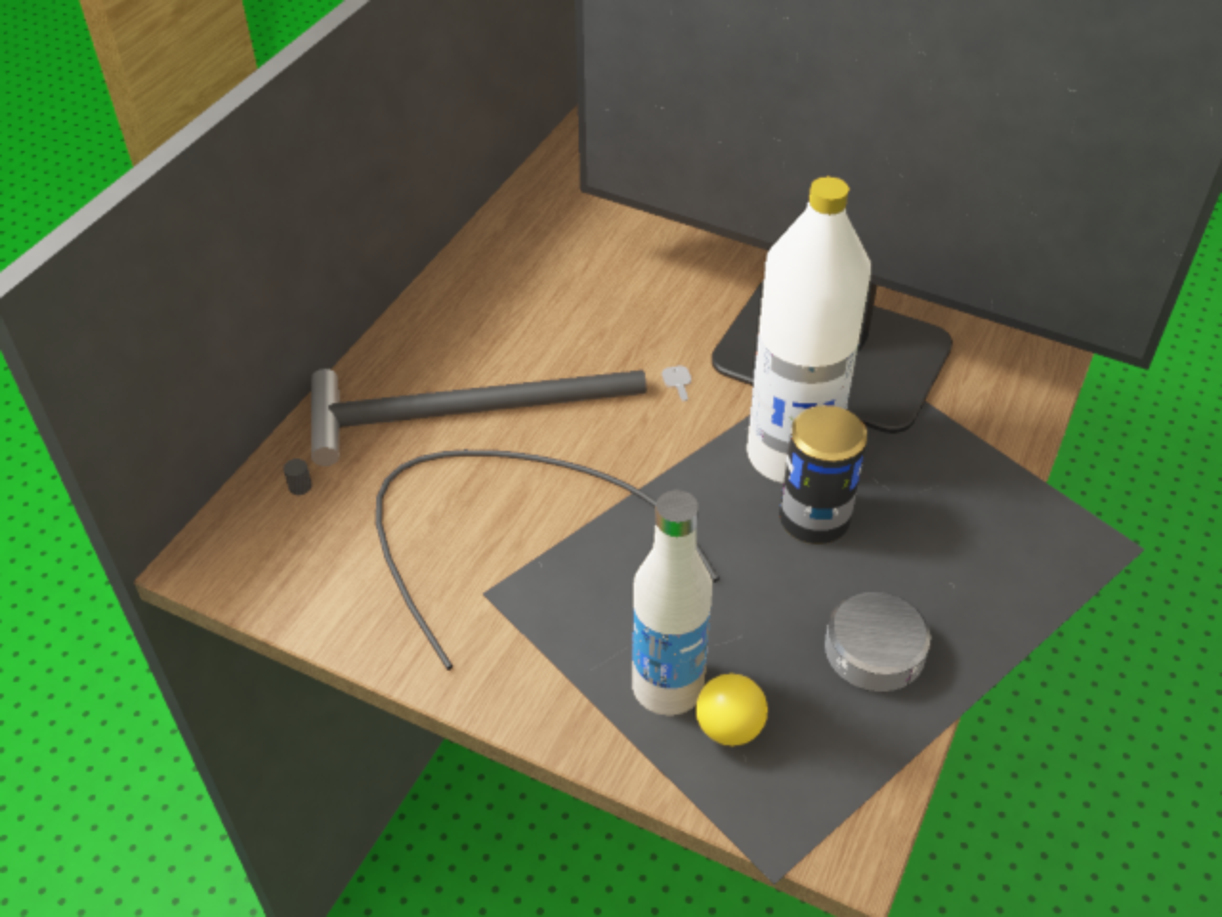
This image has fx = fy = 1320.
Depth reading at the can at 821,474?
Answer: 1137 mm.
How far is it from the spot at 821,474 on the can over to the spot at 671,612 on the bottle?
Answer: 228 mm.
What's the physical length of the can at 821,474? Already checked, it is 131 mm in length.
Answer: 131 mm.
